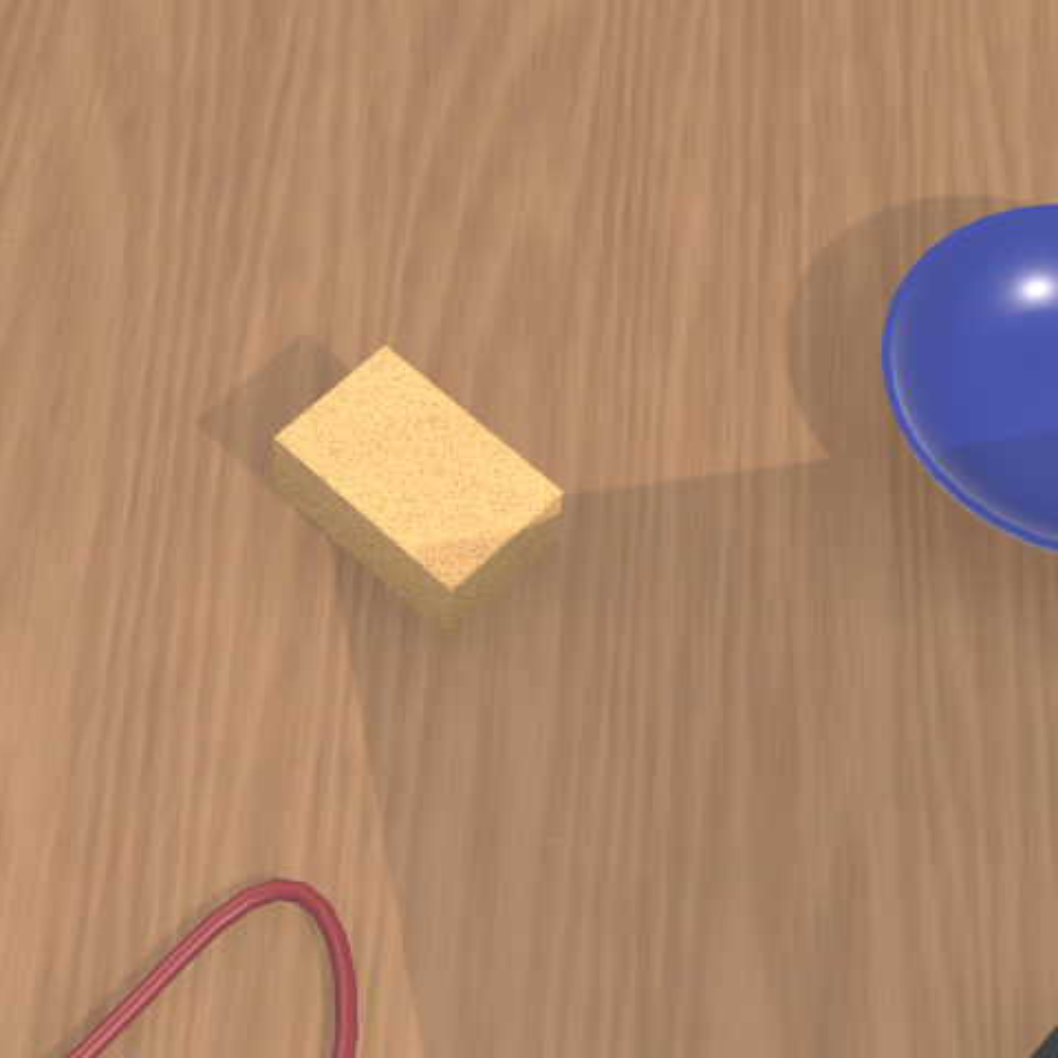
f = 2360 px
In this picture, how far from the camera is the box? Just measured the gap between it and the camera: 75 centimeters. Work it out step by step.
Distance from the camera = 75.0 cm, as given
Answer: 75.0 cm
